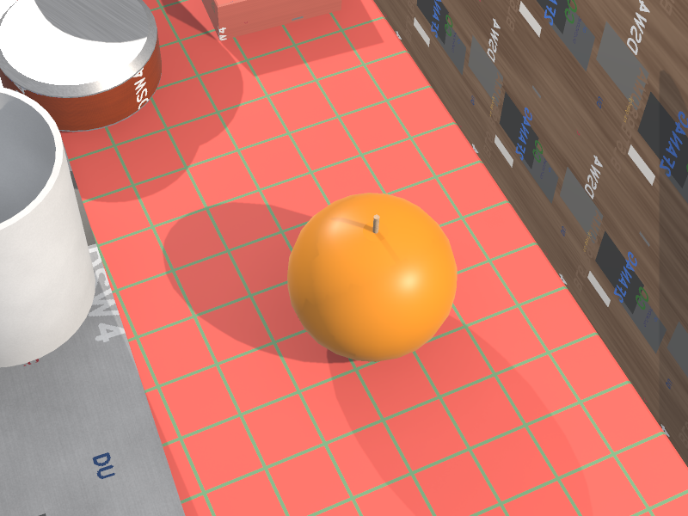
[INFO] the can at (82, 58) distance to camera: 64.5 cm
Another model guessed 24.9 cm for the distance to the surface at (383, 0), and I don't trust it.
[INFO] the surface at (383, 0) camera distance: 128.8 cm
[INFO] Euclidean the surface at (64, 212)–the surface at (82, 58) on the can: 13.6 cm
